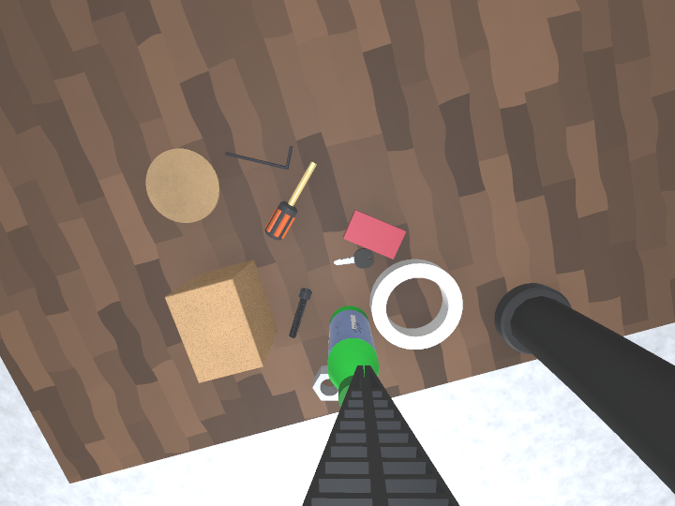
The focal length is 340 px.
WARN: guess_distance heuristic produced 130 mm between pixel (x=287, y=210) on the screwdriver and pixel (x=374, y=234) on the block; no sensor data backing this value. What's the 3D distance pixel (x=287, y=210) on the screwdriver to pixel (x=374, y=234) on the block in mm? 105 mm.
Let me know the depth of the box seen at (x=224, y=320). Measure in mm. 340 mm.
